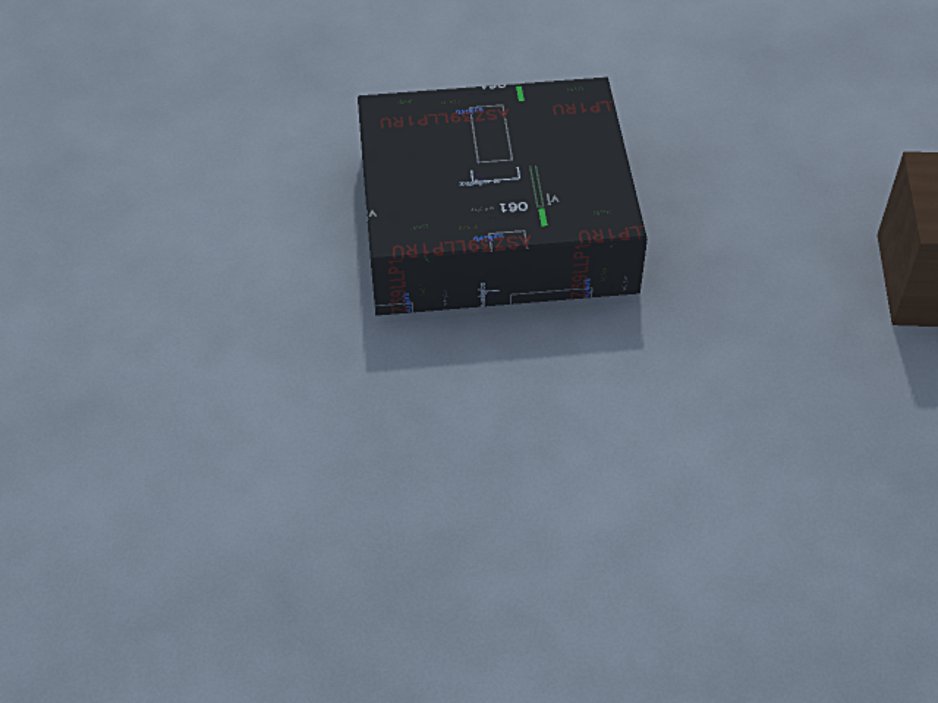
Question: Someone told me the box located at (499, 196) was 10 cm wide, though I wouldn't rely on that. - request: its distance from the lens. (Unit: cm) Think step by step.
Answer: True size: about 8.4 cm
Edge pixels: (367, 205), (633, 183)
Size in the image = sqrt((633 - 367)^2 + (205 - 183)^2) = 267 px
Focal length: about 1440 px
Depth = focal length * true size / size in the image = 1440 * 8.4 / 267 = 45.3 cm
